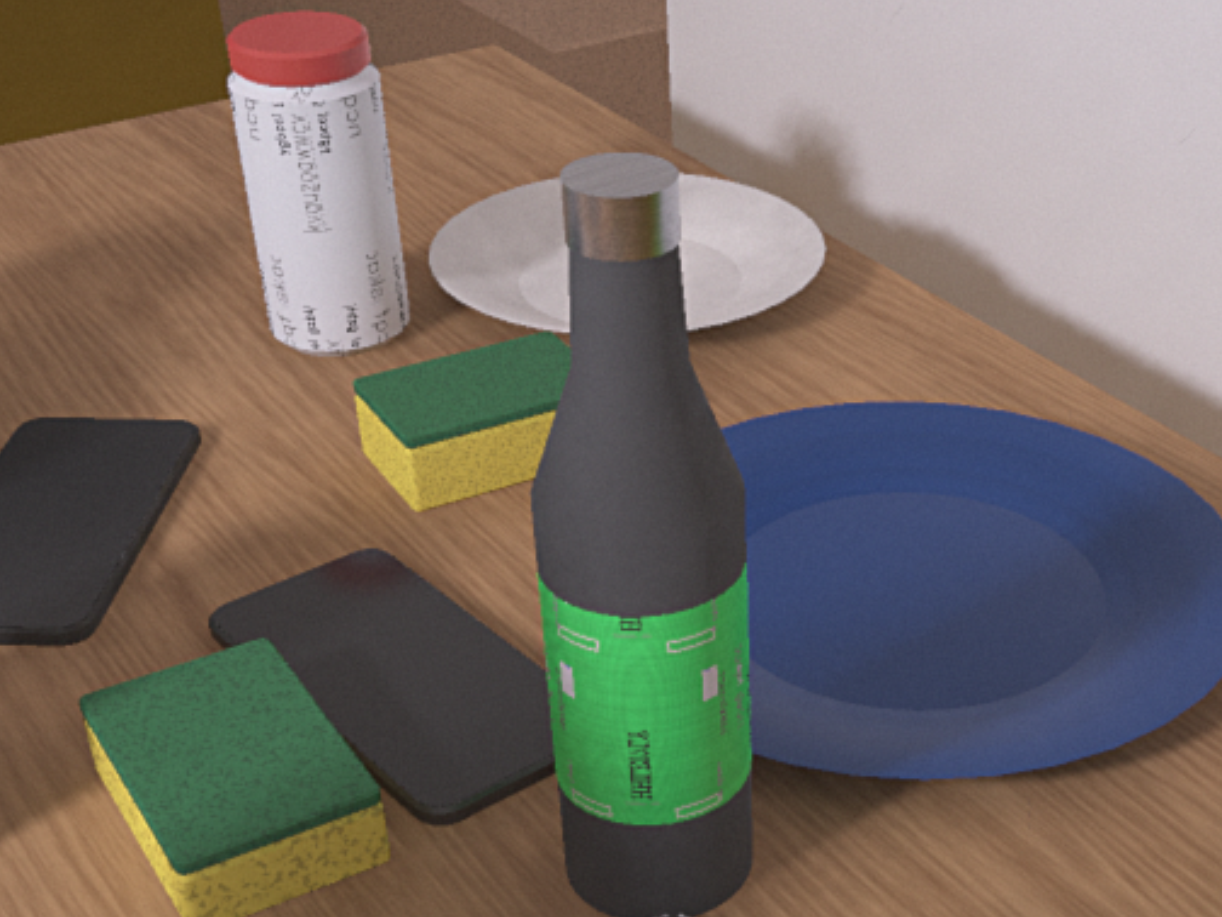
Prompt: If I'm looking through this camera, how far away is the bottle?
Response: It's roughly 0.539 meters from the lens.

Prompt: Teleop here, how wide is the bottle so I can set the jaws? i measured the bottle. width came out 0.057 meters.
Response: From what you told me, 0.057 meters.

